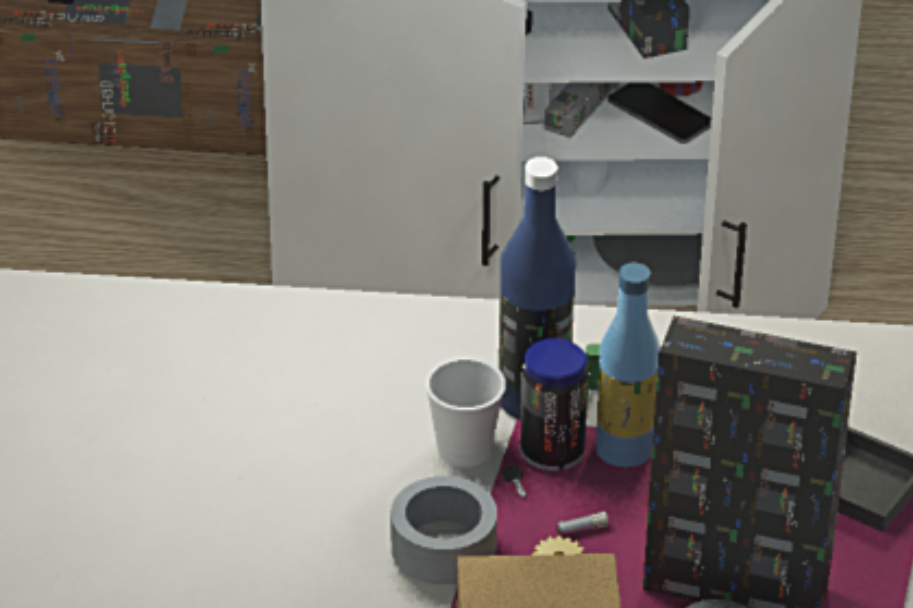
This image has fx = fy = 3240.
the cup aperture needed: 0.07 m
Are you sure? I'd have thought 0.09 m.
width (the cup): 0.07 m
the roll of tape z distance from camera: 3.23 m
